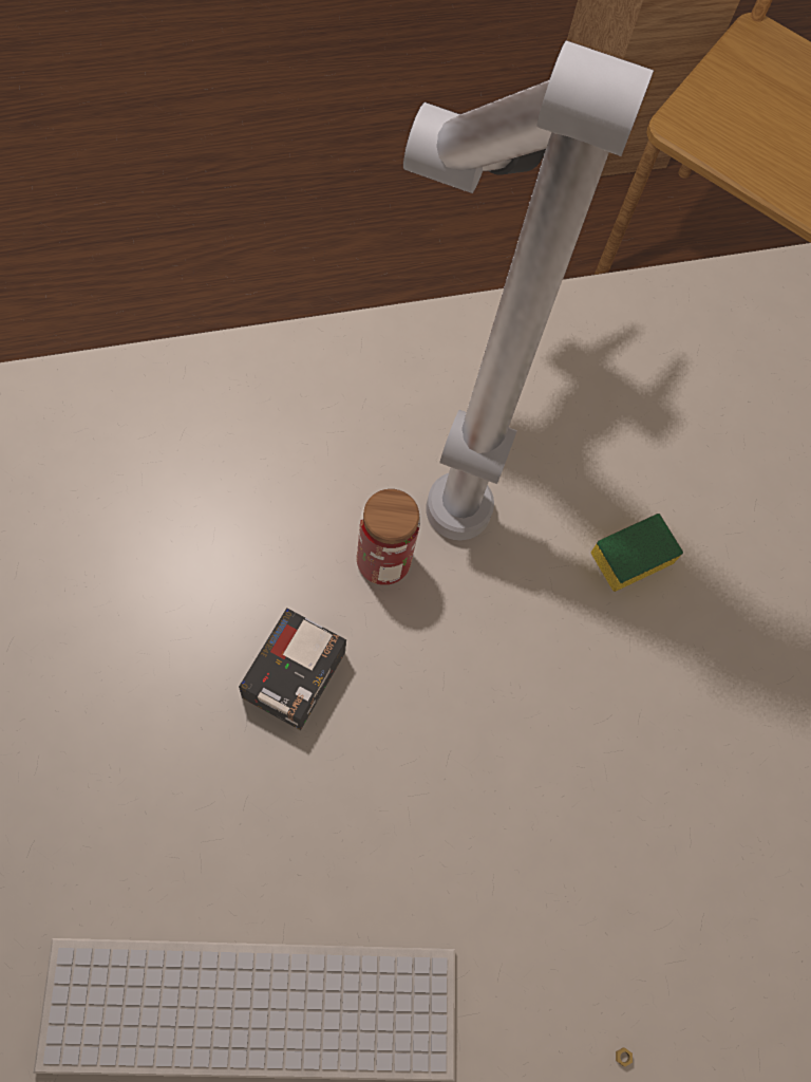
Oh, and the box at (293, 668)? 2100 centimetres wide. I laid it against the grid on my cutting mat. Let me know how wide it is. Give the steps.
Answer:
2100 centimetres can't be right, so I'll go by the picture.
Distance from the camera ≈ 122.7 cm
Edges: (260, 649), (325, 686)
Span in the image = √((325 - 260)² + (686 - 649)²) = 75 px
Focal length ≈ 1070 px
Real span = distance from the camera × span in the image / focal length = 122.7 × 75 / 1070 = 8.6 cm
